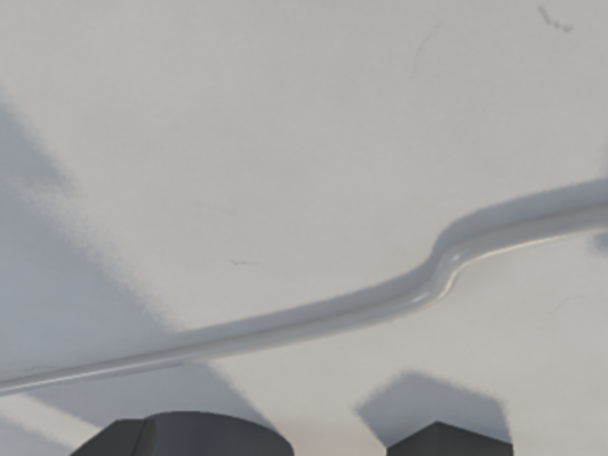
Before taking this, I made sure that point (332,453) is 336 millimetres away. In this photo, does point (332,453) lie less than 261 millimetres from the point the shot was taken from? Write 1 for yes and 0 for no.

0

